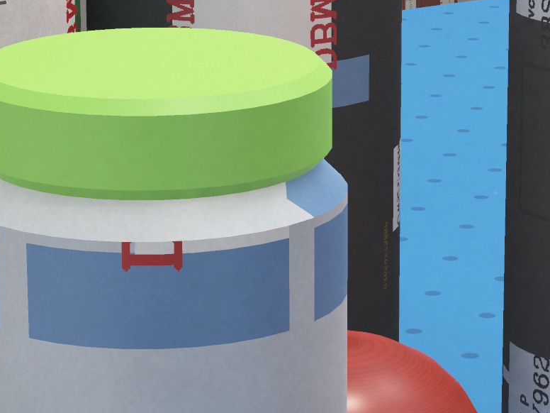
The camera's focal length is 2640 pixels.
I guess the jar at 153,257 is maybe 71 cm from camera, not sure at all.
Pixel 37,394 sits 39 cm from the camera.
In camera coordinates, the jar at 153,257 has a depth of 38 cm.
